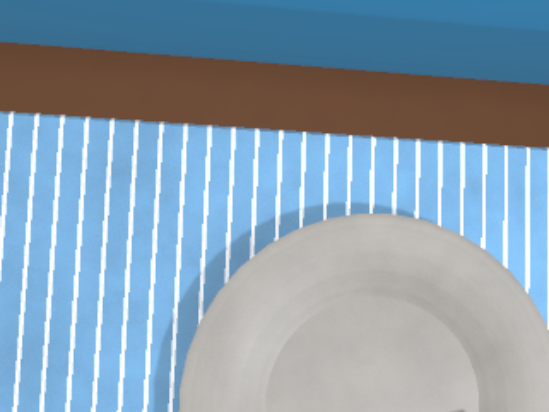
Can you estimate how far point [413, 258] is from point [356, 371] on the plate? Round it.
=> 7 cm
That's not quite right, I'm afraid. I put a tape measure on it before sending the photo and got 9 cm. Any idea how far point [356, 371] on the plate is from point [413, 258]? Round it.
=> 9 cm
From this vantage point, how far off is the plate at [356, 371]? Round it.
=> 55 cm
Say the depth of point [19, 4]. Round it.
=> 151 cm
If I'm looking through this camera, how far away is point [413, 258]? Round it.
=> 56 cm
